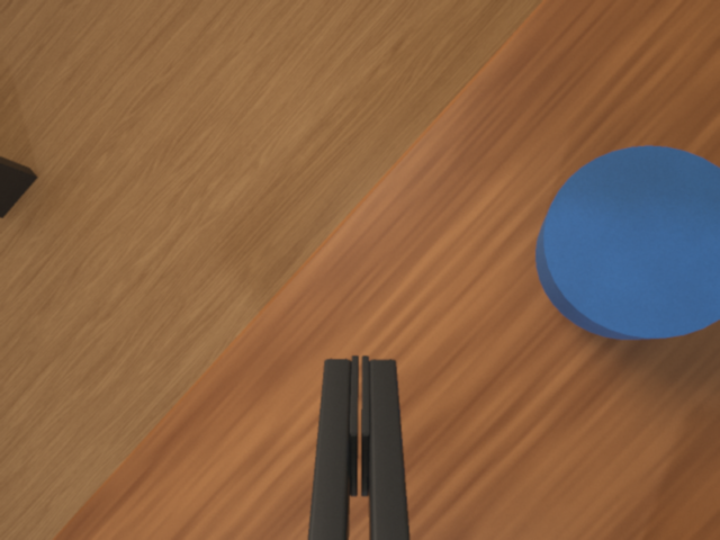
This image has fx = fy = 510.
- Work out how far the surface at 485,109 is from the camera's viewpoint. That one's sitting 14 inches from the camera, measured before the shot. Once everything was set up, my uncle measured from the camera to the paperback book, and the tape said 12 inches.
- 14 inches
